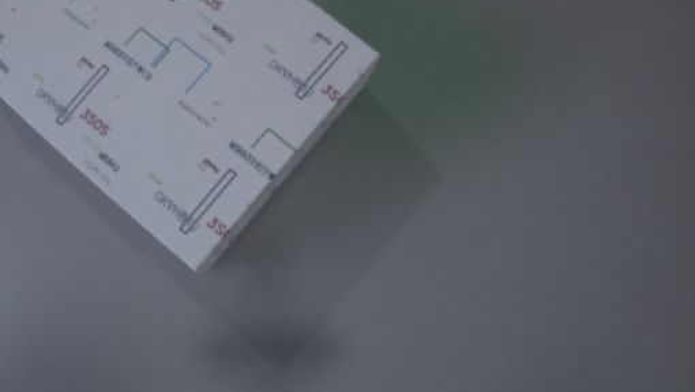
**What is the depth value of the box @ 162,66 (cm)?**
19.2 cm

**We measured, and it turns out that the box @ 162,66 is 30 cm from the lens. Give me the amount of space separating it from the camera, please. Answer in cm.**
30 cm

